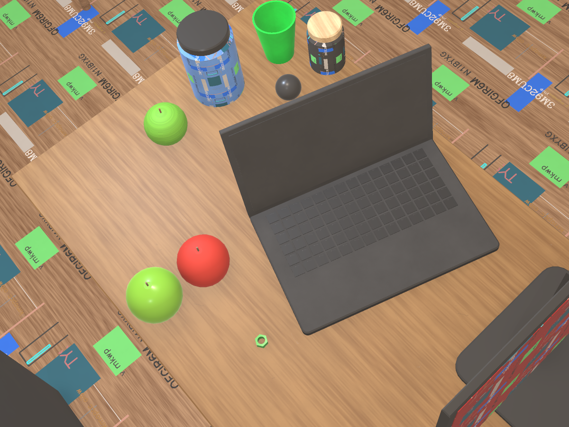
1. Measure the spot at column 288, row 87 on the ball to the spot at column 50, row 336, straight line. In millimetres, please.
1075 millimetres
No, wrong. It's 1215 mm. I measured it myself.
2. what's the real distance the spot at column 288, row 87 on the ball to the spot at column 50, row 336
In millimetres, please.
1215 millimetres
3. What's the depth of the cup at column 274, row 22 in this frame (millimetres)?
1445 millimetres
